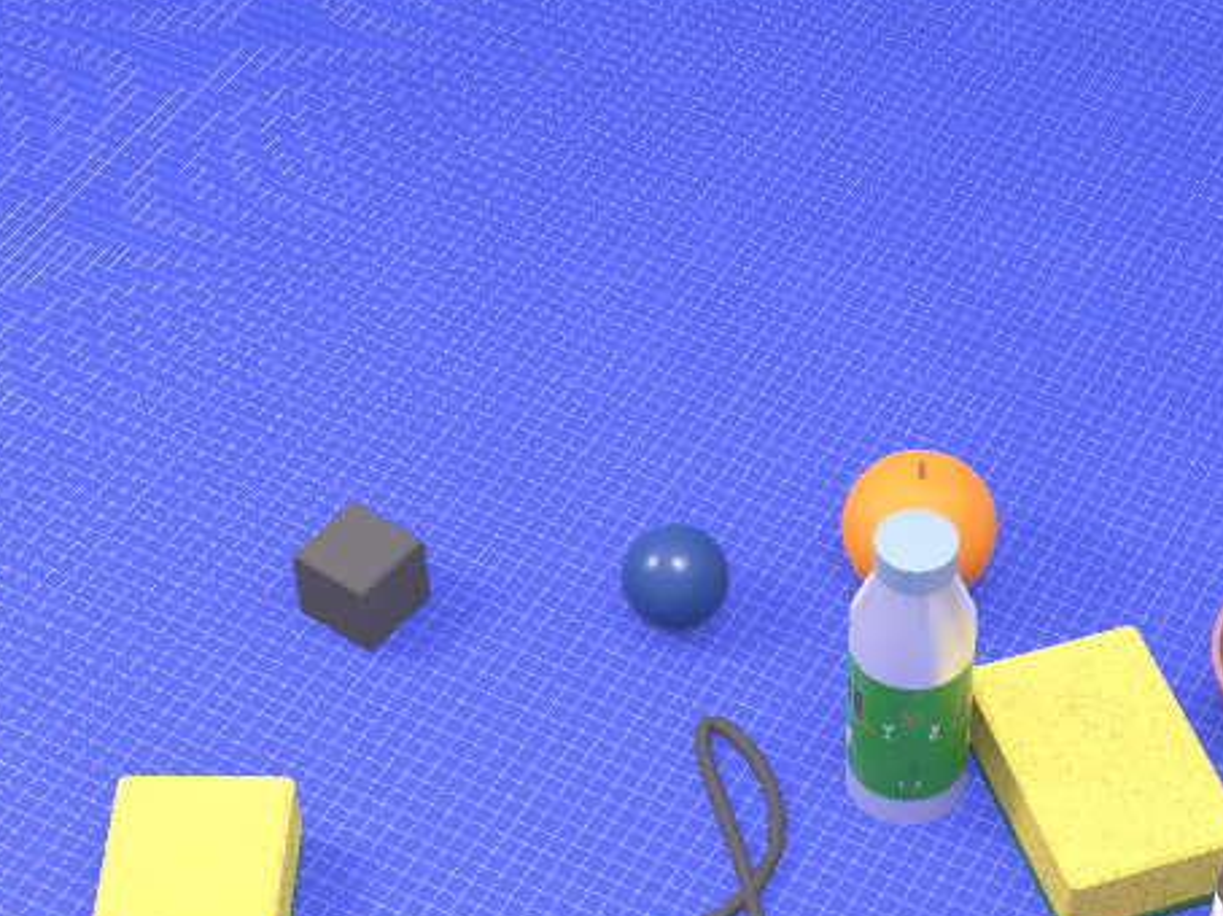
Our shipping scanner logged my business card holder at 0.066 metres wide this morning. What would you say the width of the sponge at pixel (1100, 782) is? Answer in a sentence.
The span of the sponge at pixel (1100, 782) from edge to edge is 0.08 metres.
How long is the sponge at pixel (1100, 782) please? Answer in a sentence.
The true length of the sponge at pixel (1100, 782), not its pixel size, is 0.12 metres.
